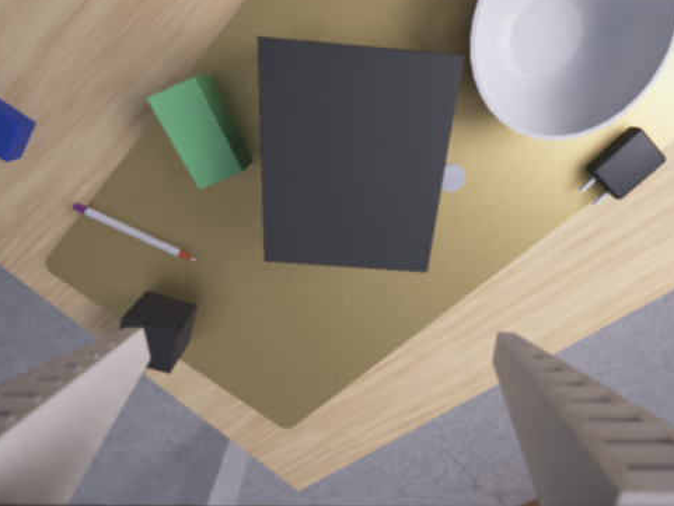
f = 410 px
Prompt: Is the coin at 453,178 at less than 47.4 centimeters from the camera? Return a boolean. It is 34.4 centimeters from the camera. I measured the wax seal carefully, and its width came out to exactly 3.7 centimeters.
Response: True.

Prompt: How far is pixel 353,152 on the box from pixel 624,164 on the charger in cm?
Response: The straight-line distance between pixel 353,152 on the box and pixel 624,164 on the charger is 22.9 centimeters.

